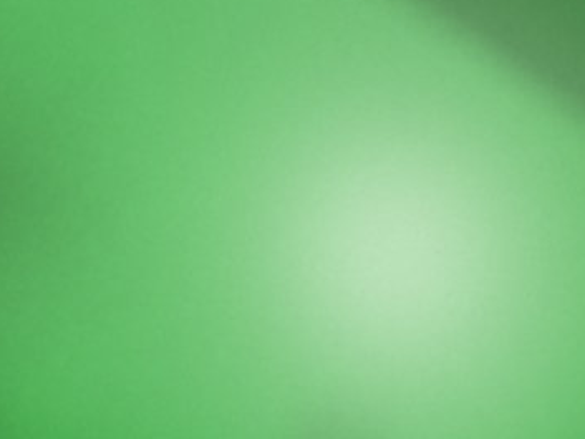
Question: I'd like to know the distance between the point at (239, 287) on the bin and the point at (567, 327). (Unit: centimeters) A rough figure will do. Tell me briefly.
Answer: Approximately 8 cm.

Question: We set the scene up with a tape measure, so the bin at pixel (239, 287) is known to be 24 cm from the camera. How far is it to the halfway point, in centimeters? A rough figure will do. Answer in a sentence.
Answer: That comes to 12 cm.

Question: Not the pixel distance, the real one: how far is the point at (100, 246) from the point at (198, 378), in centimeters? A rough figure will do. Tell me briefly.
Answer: Straight line: 4 cm.

